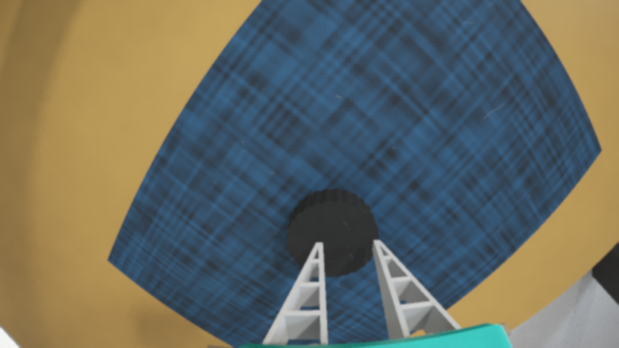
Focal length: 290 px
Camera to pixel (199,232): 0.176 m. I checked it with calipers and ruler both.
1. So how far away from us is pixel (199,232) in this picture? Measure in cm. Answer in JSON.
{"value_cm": 17.6}
